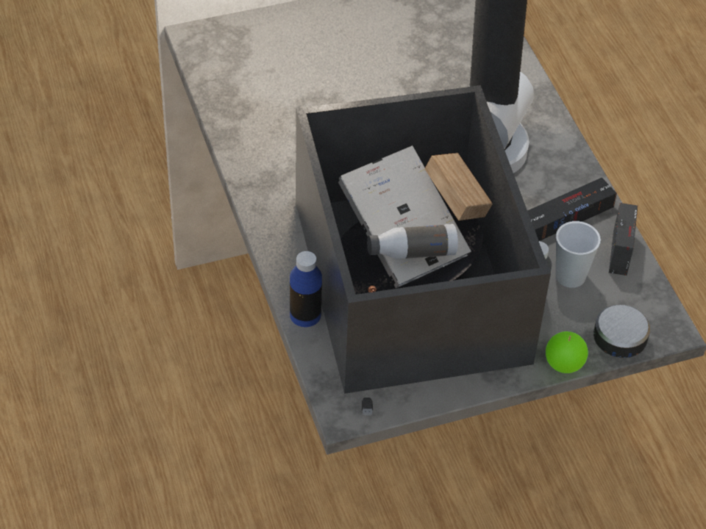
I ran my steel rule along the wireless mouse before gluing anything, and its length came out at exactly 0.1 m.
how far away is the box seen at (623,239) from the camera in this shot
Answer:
about 2.7 m
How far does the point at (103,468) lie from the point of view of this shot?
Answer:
about 3.3 m
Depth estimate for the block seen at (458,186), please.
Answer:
about 2.6 m
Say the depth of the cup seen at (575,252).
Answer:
about 2.7 m
